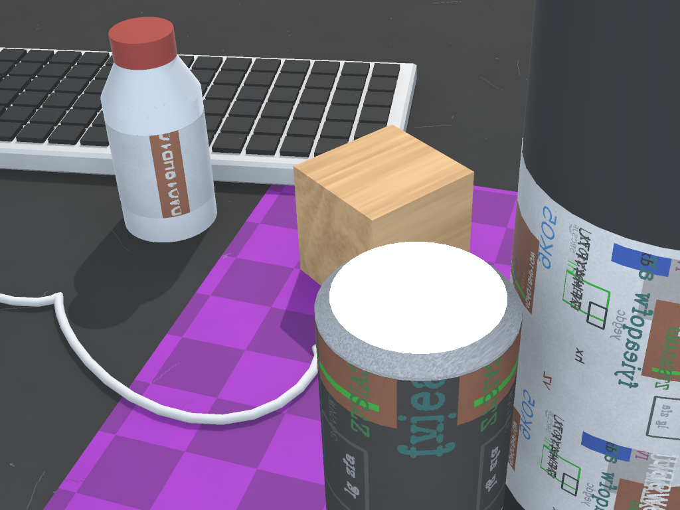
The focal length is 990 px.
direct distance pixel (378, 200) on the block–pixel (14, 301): 17.9 centimetres
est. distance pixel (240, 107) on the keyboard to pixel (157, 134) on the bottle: 11.9 centimetres
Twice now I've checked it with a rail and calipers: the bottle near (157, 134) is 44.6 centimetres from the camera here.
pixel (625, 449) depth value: 25.7 centimetres
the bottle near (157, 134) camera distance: 44.6 centimetres
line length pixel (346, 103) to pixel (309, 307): 15.9 centimetres
